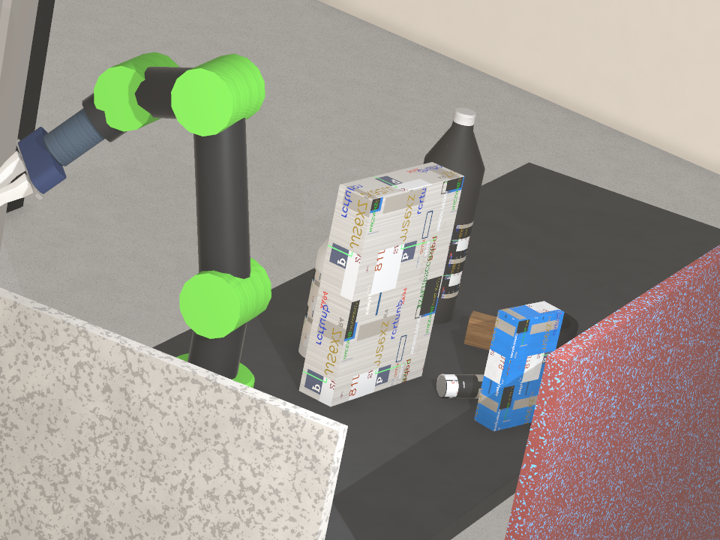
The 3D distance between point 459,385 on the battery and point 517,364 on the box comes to 0.12 m.
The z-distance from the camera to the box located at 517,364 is 3.74 m.
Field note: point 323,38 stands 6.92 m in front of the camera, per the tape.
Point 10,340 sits 2.92 m from the camera.
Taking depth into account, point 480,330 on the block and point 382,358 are 0.24 m apart.
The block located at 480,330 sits 3.66 m from the camera.
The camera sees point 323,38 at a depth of 6.92 m.
